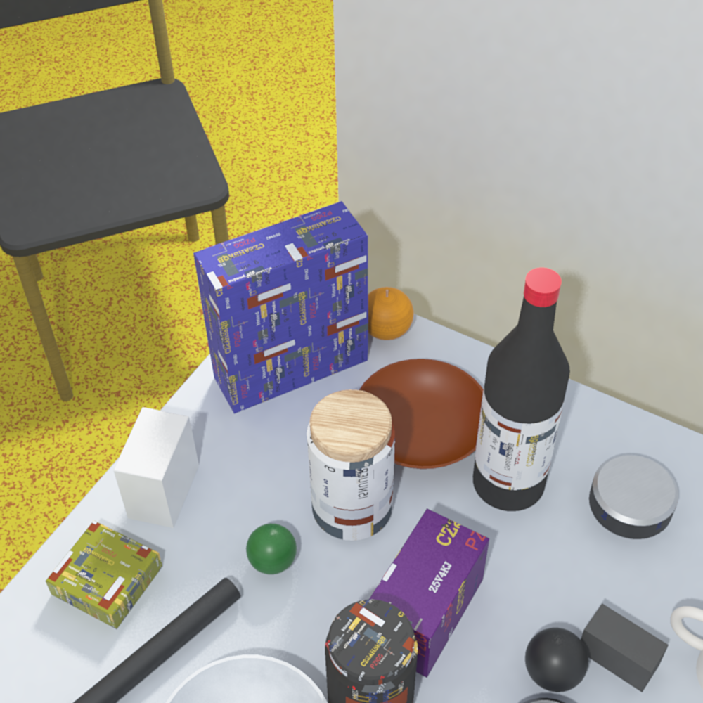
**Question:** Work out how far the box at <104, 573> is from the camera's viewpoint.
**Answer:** Approximately 1.071 m

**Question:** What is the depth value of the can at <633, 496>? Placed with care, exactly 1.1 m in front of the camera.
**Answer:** 1.1 m

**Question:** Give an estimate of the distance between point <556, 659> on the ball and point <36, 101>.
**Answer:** Approximately 2.494 m

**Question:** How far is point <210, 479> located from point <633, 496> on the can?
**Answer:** Approximately 0.428 m

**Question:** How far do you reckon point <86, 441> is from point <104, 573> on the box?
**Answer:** Approximately 1.273 m

